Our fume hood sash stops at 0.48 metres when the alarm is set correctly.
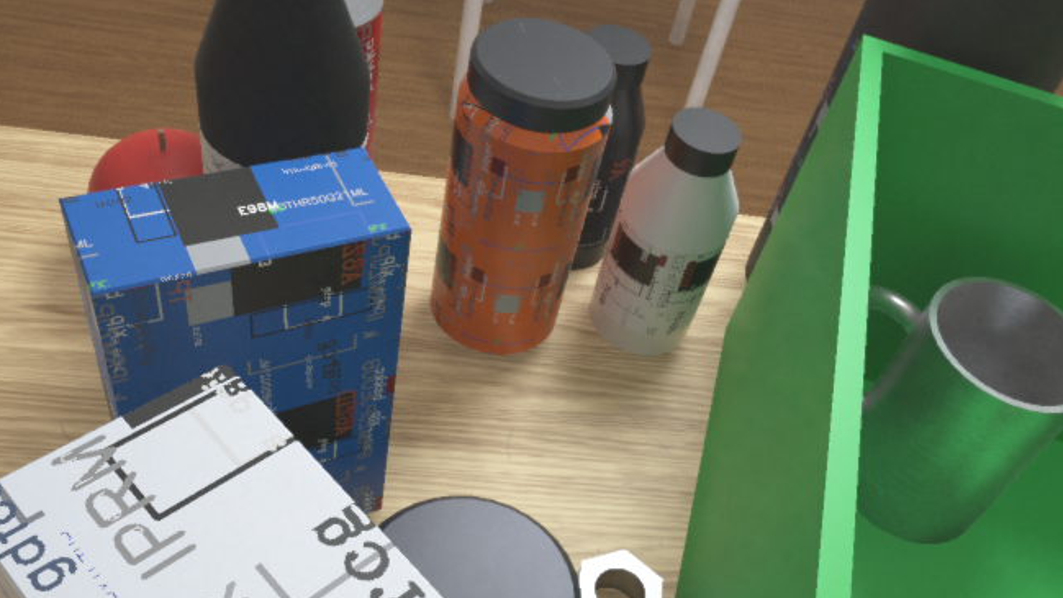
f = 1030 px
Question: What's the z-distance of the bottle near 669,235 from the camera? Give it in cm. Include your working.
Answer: True size ≈ 4.9 cm
Edges: (618, 209), (721, 252)
Size in the image = √((721 − 618)² + (252 − 209)²) = 112 px
Distance from the camera = focal length × true size ÷ size in the image = 1030 × 4.9 ÷ 112 = 45.1 cm
